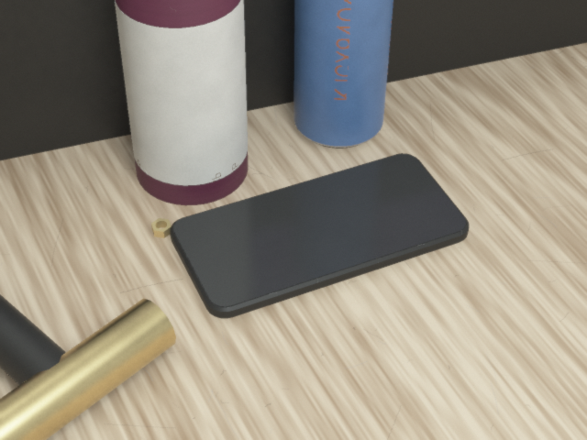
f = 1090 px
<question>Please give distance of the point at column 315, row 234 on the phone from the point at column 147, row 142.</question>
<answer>4 in</answer>
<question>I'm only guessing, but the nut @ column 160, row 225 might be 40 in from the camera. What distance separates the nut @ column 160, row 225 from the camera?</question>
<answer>23 in</answer>
